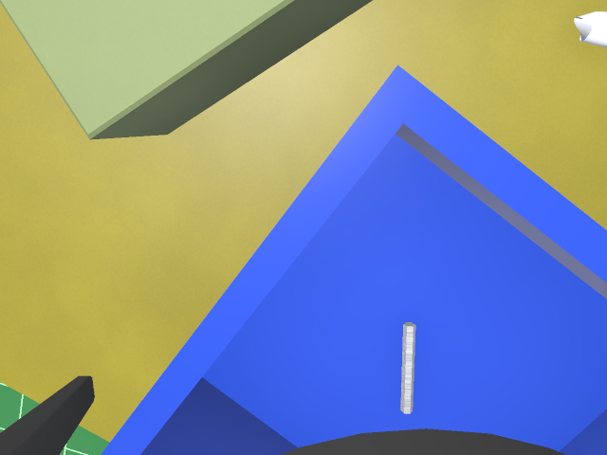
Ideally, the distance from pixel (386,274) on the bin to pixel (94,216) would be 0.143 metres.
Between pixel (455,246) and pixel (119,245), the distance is 0.117 metres.
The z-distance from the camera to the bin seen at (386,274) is 0.158 metres.
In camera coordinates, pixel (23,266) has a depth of 0.176 metres.
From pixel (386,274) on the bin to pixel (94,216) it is 0.105 metres.
